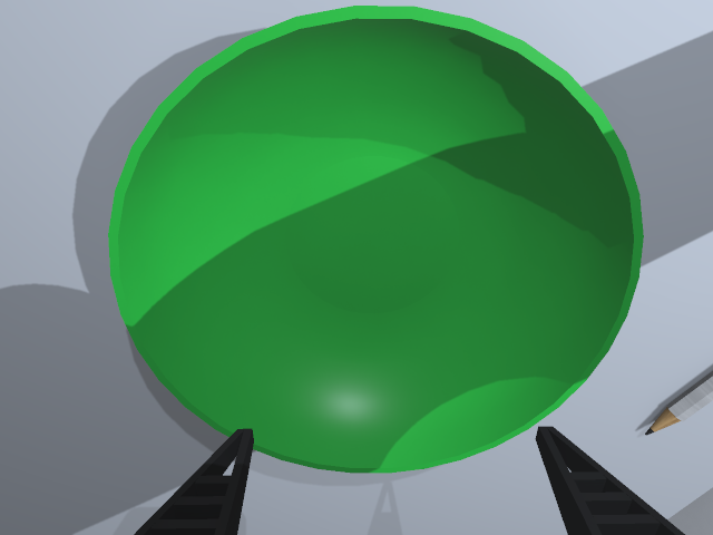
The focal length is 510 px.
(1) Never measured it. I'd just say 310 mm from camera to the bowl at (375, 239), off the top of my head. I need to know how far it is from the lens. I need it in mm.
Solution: 210
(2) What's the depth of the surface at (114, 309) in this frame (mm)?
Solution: 231
